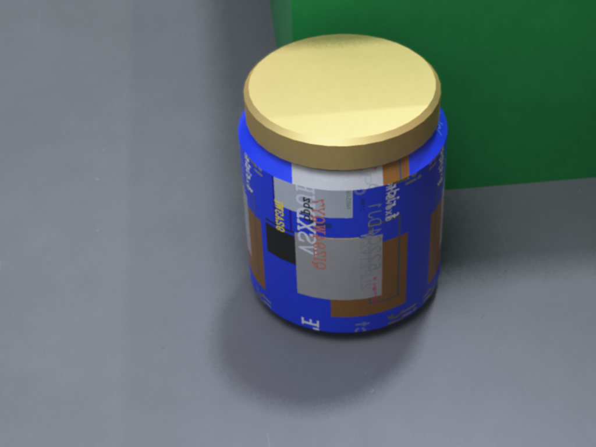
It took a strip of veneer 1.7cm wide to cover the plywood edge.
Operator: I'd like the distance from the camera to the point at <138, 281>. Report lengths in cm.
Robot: Its depth is about 53.2 cm.
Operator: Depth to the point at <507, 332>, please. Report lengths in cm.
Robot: It's 50.1 cm away.
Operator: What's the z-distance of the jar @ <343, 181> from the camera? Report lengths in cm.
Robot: Depth: 44.8 cm.
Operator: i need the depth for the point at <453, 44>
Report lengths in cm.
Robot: I'd estimate 52.2 cm.
